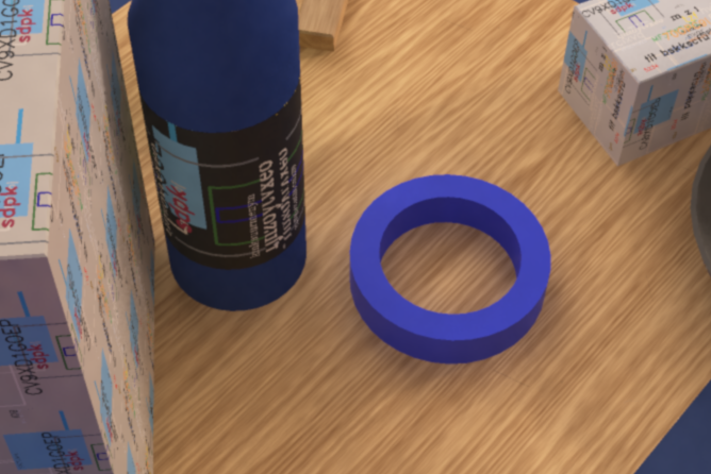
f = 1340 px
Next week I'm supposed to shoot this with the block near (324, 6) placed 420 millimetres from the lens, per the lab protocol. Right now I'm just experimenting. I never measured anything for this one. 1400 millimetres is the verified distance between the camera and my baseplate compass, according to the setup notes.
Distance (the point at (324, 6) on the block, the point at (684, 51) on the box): 229 millimetres.
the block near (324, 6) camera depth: 836 millimetres.
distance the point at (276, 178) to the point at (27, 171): 235 millimetres.
